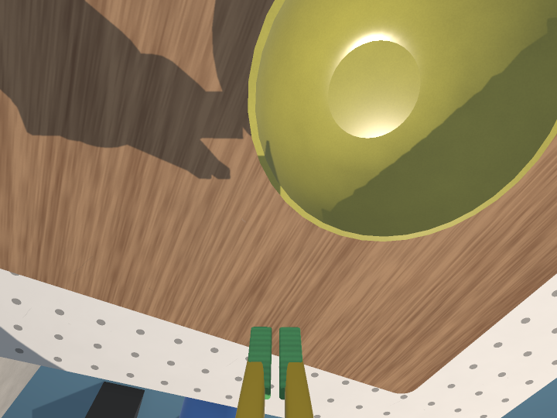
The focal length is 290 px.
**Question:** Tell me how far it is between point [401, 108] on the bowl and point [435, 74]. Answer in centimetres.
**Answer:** About 2.2 cm apart.

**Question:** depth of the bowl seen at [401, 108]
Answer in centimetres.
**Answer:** The camera is 16.5 cm from the bowl seen at [401, 108].

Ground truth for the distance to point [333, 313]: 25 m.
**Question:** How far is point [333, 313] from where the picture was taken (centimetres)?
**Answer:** Roughly 24.9 cm. The 25 m figure must have the wrong number or unit.

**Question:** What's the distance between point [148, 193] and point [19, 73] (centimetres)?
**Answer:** Approximately 9.2 cm.

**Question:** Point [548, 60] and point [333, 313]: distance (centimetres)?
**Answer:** My estimate is 20.7 cm.

